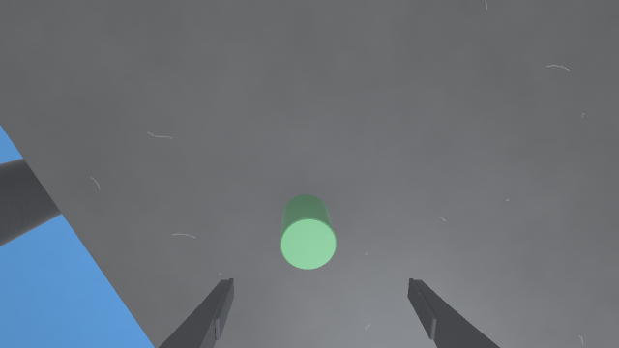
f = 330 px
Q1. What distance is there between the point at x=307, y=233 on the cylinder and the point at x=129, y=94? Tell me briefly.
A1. My estimate is 0.144 meters.

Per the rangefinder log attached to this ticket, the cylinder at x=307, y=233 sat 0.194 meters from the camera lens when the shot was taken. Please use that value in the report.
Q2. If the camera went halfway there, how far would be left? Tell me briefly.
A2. That would be 0.097 meters.

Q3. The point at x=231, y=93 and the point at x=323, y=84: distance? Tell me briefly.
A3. It comes to 0.06 meters.

